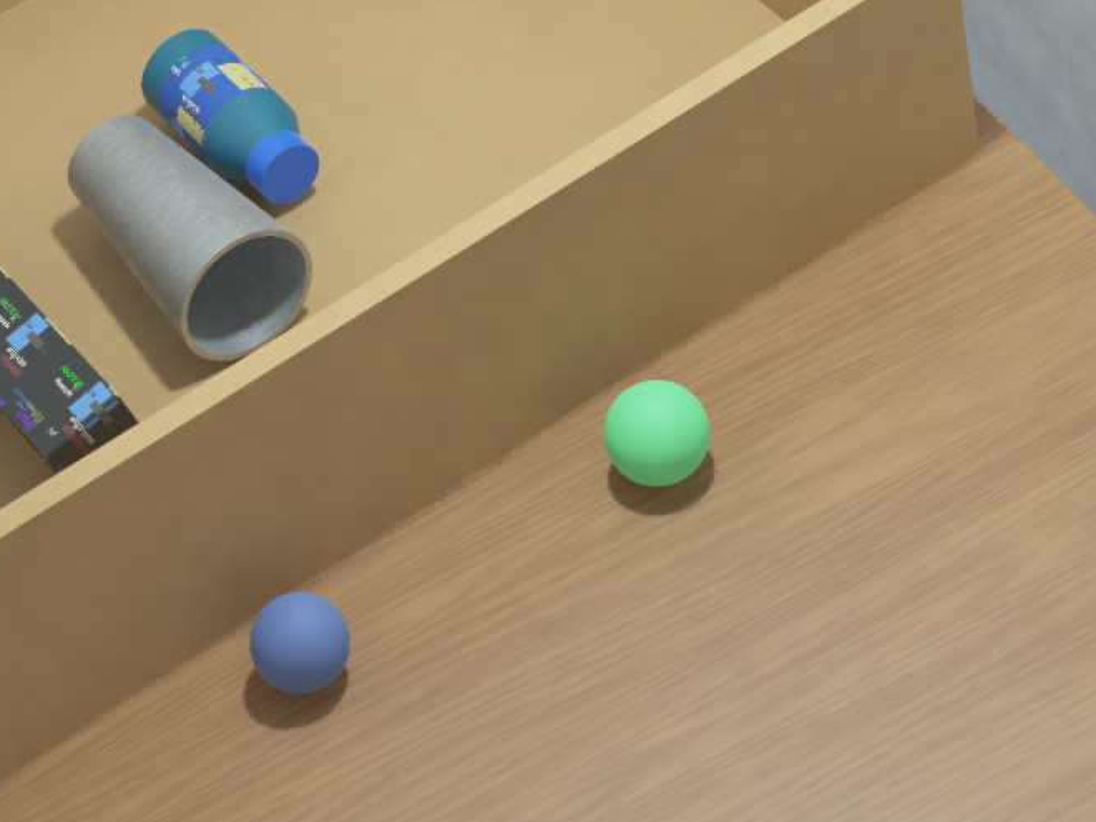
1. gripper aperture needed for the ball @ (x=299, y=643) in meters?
roughly 0.04 m
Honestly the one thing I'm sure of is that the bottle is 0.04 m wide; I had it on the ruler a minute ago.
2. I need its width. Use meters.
0.04 m
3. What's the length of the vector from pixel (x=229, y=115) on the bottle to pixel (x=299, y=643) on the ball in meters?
roughly 0.27 m
